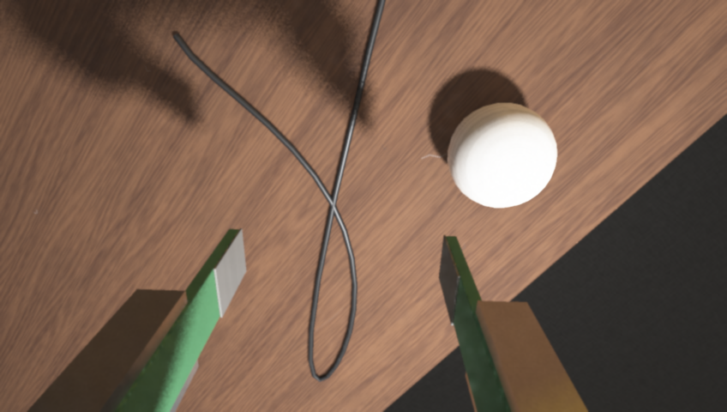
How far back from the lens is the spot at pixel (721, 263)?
Looks like 120.2 cm.
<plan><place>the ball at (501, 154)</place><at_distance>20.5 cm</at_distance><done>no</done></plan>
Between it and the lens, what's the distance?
The depth is 20.8 cm.
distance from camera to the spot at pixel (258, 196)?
Depth: 28 cm.
